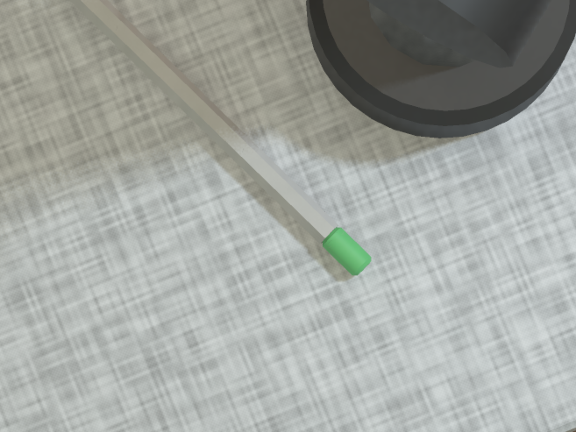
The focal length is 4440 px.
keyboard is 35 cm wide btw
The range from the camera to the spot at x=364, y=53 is 131 cm.
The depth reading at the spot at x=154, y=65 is 134 cm.
